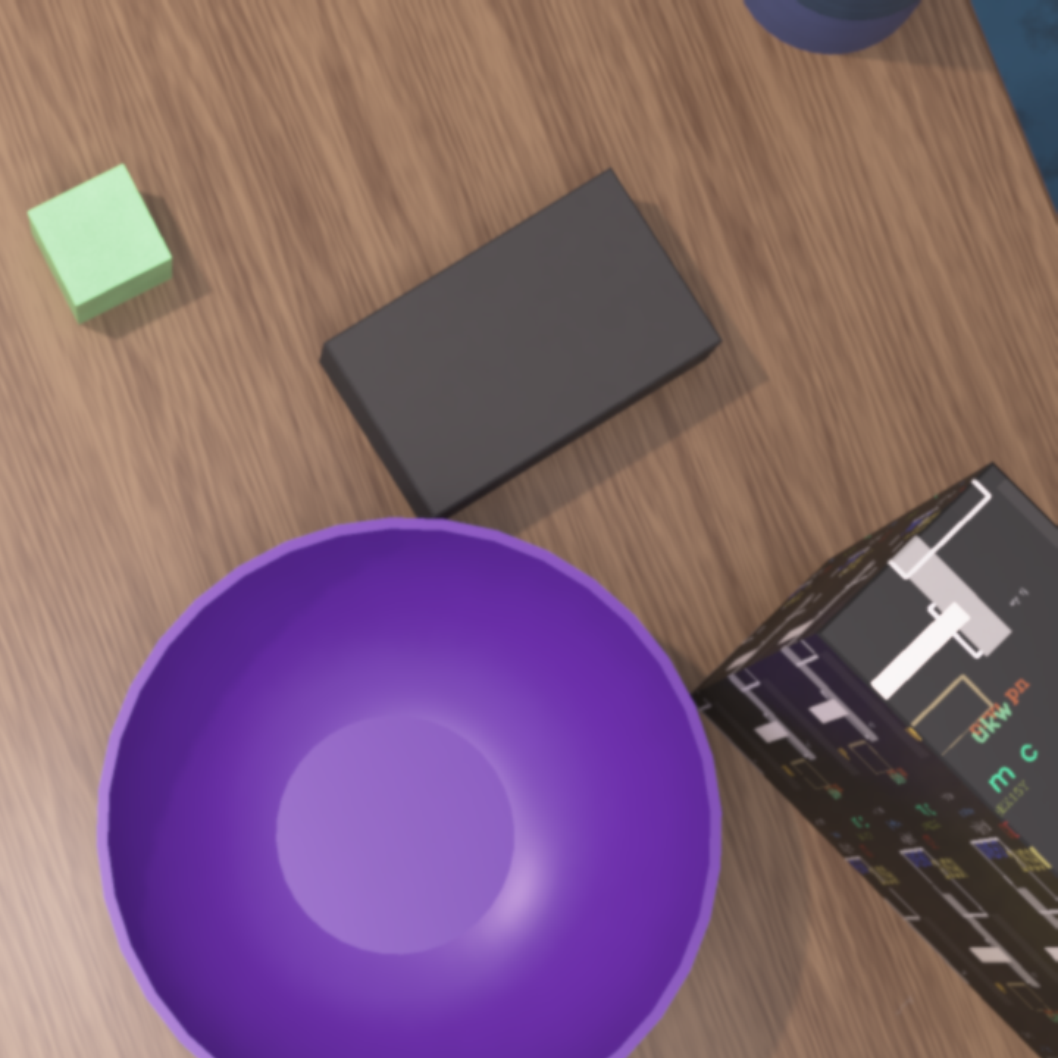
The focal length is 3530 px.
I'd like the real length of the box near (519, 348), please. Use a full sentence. The overall length of the box near (519, 348) works out to 4.1 inches.
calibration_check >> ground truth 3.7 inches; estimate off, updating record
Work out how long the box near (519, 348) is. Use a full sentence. The true length of the box near (519, 348), not its pixel size, is 3.7 inches.
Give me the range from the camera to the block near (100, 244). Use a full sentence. The distance from the camera to the block near (100, 244) is 37.4 inches.
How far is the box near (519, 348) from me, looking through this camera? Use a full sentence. Along the camera's viewing axis, the box near (519, 348) is 37.1 inches out.
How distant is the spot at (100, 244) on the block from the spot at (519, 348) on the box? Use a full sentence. As the crow flies, the spot at (519, 348) on the box to the spot at (100, 244) on the block is 4.6 inches.
